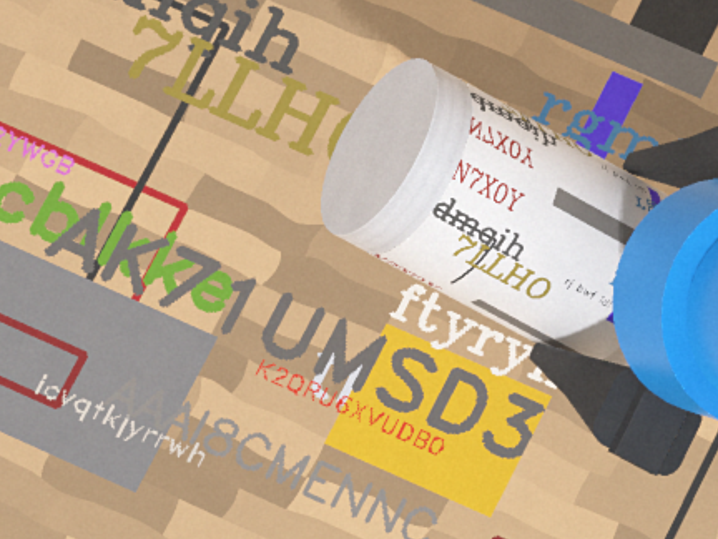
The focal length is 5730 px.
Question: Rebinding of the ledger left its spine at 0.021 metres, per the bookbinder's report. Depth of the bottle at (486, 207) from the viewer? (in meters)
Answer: ~1.9 metres

